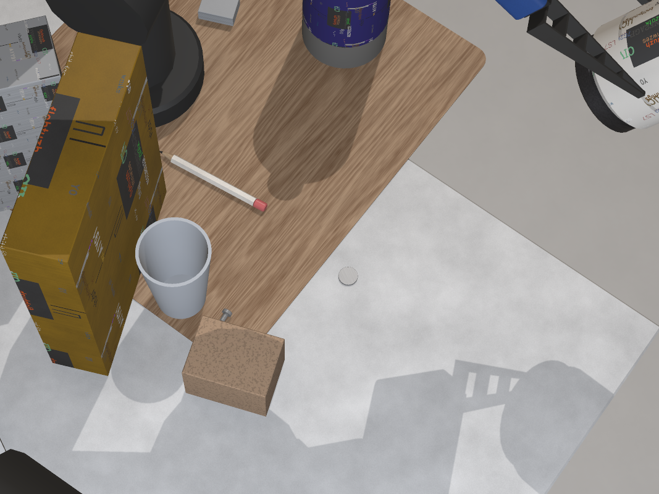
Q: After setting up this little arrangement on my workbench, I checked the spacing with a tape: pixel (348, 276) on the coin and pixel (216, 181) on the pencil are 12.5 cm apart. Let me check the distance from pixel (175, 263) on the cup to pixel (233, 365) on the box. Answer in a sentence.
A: The direct distance between pixel (175, 263) on the cup and pixel (233, 365) on the box works out to 10.2 cm.
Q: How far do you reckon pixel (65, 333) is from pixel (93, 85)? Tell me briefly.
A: The Euclidean distance from pixel (65, 333) to pixel (93, 85) measures 17.9 cm.
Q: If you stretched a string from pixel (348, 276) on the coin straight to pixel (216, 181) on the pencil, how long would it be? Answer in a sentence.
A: Measured point to point, pixel (348, 276) on the coin and pixel (216, 181) on the pencil are 12.5 cm apart.
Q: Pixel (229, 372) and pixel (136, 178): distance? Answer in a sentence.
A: Taking depth into account, pixel (229, 372) and pixel (136, 178) are 14.8 cm apart.
